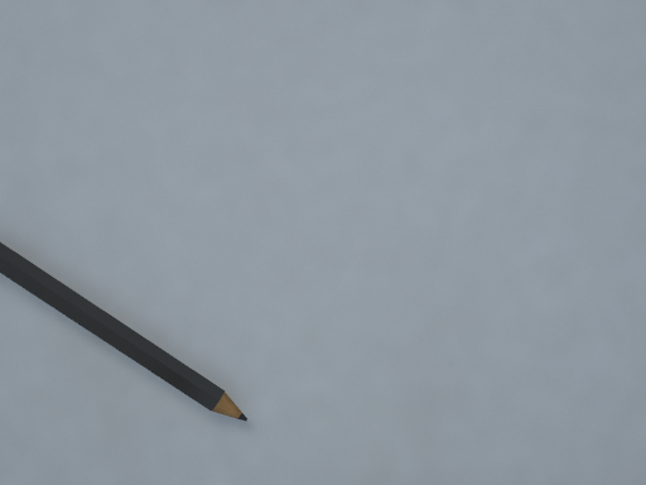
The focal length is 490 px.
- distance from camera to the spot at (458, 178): 0.15 m
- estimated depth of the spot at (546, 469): 0.164 m
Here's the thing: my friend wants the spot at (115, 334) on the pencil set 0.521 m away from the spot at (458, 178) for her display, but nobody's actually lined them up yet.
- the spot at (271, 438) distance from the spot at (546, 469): 0.093 m
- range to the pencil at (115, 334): 0.147 m
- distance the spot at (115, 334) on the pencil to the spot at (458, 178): 0.114 m
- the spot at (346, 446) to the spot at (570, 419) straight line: 0.075 m
